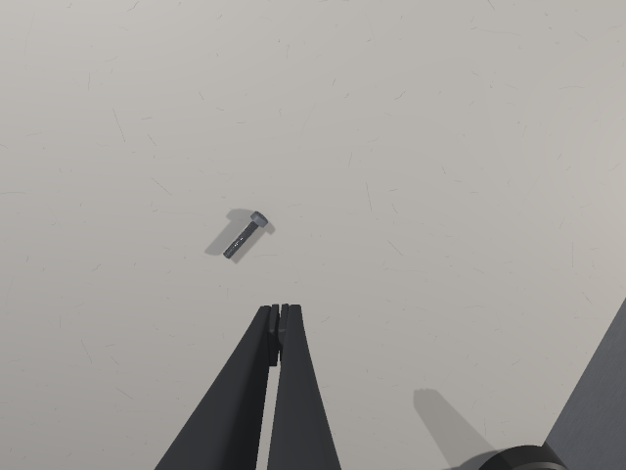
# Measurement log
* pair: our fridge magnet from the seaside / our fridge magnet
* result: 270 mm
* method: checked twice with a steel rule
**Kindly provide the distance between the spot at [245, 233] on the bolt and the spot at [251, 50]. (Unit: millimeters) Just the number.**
111

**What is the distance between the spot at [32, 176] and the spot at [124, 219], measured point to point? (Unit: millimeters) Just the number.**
59

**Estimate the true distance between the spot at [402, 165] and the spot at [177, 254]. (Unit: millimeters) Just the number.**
164

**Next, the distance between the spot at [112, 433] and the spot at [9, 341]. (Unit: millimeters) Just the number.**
103

